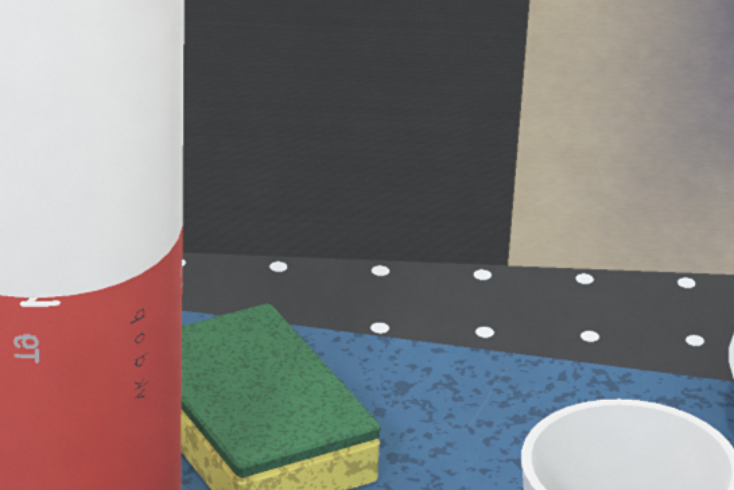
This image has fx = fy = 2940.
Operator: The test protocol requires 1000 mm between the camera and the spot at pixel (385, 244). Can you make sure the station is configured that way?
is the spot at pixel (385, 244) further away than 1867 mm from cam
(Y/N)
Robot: Y
